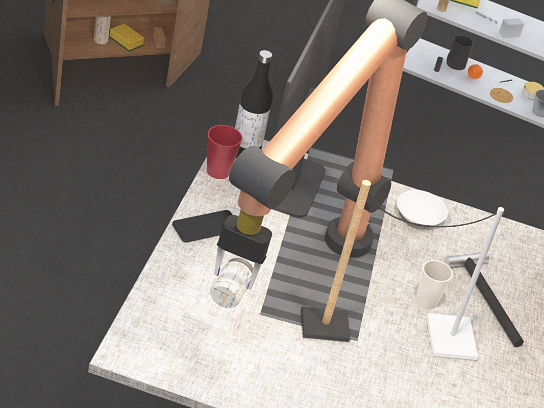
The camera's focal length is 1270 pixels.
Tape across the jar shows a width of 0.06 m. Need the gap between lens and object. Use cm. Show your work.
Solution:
True size = 6.0 cm (given)
Edges: (219, 274), (246, 290)
Size in pixels = sqrt((246 - 219)^2 + (290 - 274)^2) = 31 px
Depth = focal length * true size / size in pixels = 1270 * 6.0 / 31 = 245.8 cm
